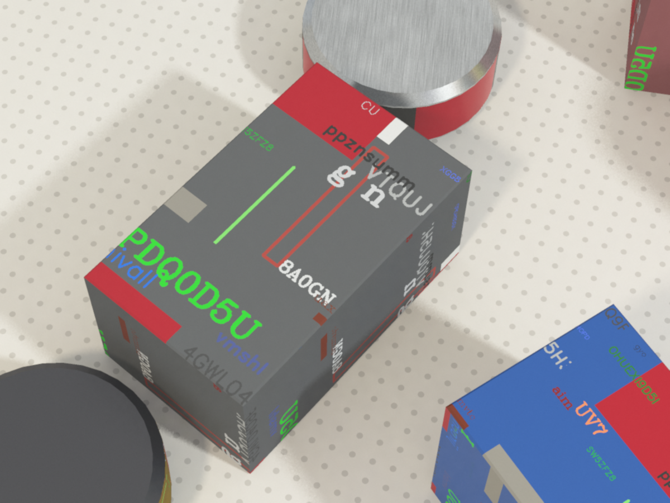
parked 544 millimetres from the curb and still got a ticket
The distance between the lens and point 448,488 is 532 millimetres.
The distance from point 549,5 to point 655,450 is 260 millimetres.
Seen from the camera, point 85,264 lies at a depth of 599 millimetres.
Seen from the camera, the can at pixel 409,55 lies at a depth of 611 millimetres.
